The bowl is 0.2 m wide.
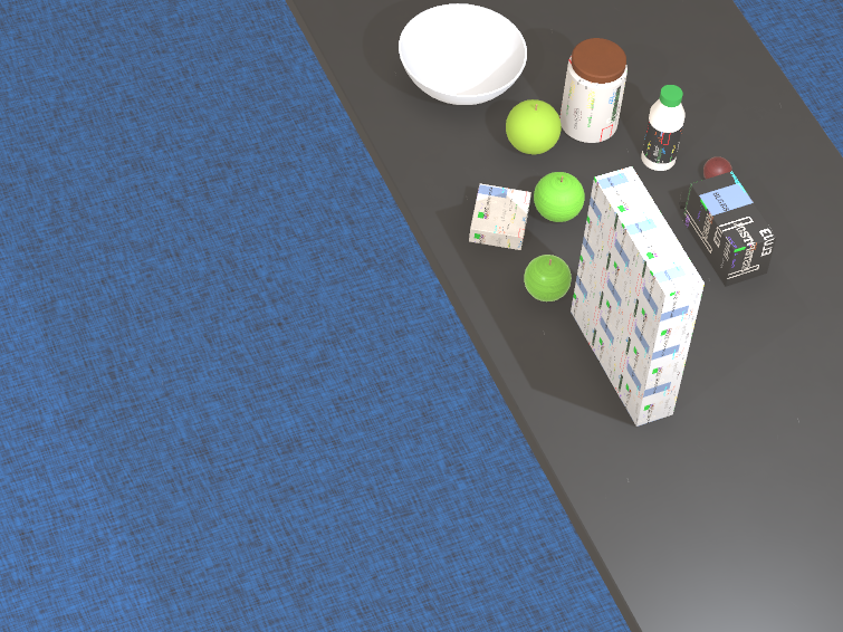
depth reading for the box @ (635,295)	3.3 m
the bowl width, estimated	0.2 m
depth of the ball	3.7 m
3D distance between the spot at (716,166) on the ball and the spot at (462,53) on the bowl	0.5 m
